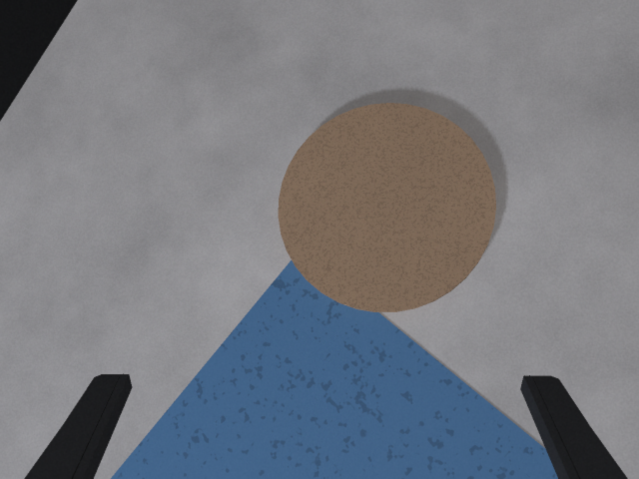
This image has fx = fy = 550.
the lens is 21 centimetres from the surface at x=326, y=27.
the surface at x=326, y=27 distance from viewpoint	21 centimetres
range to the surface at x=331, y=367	18.1 centimetres
